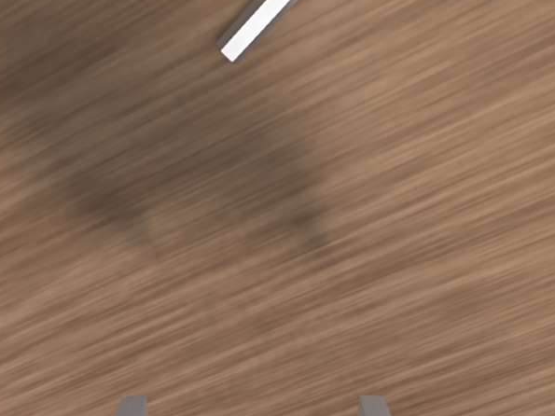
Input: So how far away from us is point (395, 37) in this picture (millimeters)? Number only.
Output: 166
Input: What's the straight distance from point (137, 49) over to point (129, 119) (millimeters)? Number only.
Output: 23
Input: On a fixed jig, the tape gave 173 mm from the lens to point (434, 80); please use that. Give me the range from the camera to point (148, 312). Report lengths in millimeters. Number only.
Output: 211
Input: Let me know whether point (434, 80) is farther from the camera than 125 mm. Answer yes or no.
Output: Yes
